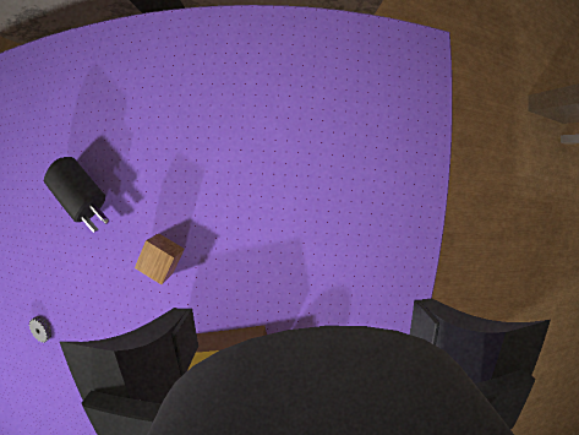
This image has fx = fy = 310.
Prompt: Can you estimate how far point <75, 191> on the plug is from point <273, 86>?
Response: approximately 16.3 cm

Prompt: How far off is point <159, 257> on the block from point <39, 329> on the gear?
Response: approximately 19 cm

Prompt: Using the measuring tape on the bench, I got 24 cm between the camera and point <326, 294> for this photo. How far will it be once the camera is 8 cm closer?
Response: 16 cm

